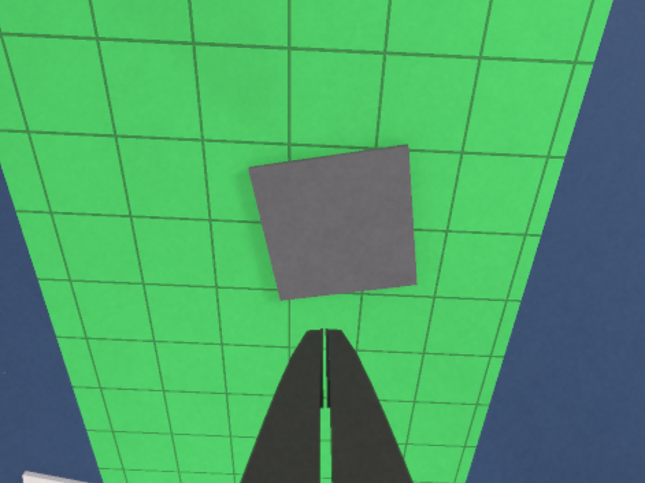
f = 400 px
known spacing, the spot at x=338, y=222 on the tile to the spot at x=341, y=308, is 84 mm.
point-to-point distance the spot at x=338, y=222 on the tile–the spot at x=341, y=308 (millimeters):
84
